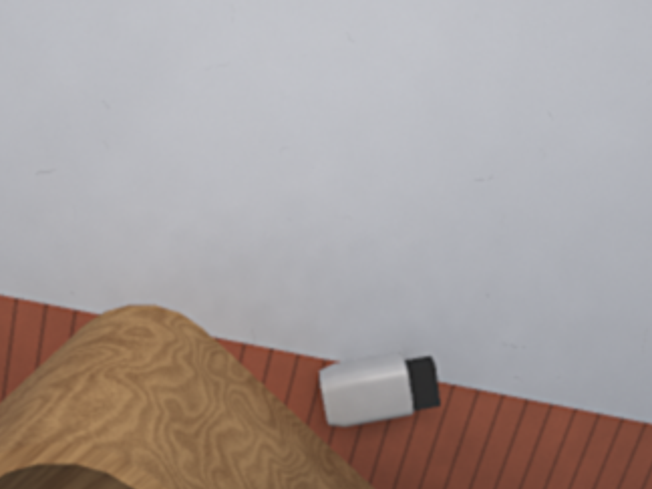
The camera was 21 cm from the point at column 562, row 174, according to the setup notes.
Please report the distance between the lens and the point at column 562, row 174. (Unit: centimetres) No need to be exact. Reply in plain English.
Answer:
21 cm from the camera.
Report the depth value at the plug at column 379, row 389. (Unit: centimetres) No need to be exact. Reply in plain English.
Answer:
The camera is 21 cm from the plug at column 379, row 389.
